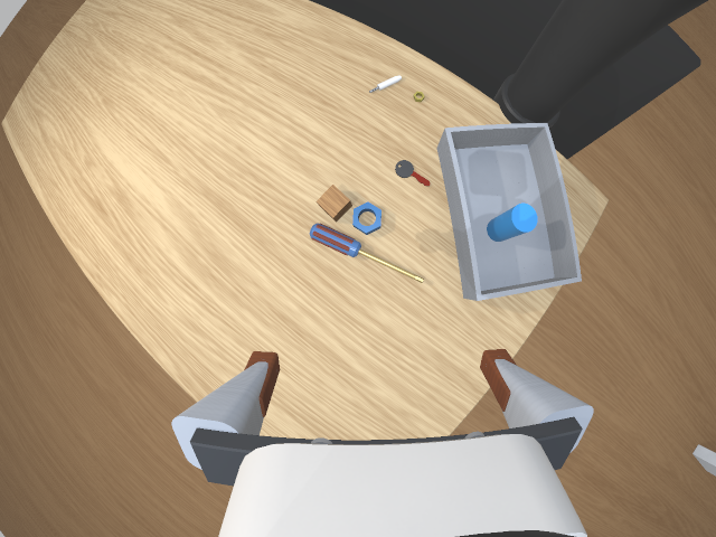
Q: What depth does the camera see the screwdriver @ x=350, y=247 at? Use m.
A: 0.378 m
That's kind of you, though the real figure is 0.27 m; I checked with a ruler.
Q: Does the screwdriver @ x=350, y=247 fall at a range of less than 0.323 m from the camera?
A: Yes
